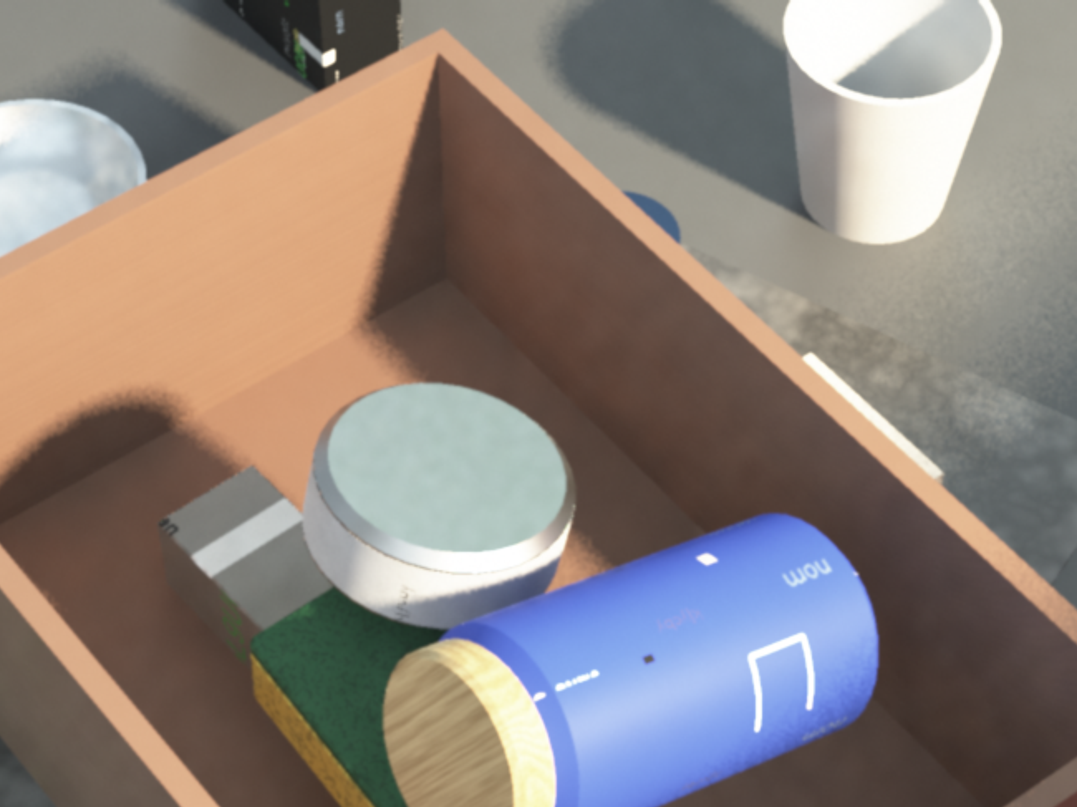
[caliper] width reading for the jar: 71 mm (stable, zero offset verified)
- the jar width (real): 71 mm.
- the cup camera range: 1132 mm.
